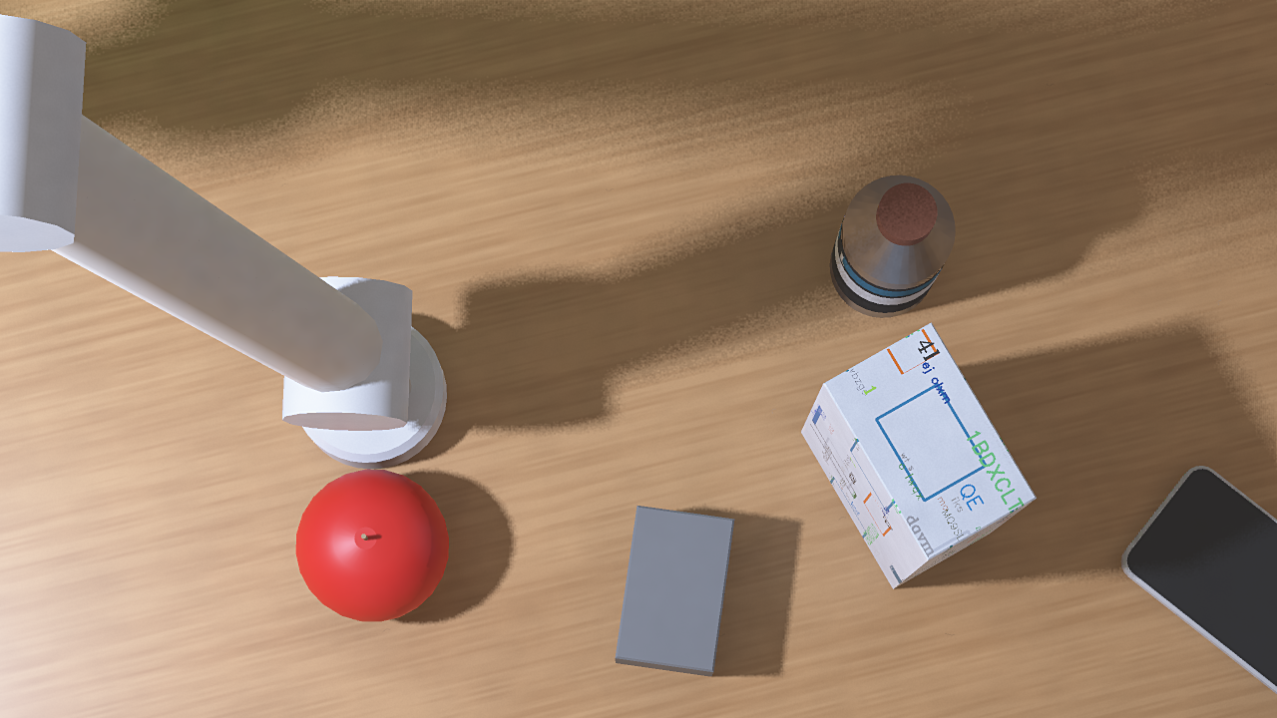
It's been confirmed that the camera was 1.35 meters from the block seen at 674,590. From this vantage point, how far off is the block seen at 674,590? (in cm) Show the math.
Distance = 135.0 cm (given)
Answer: 135.0 cm
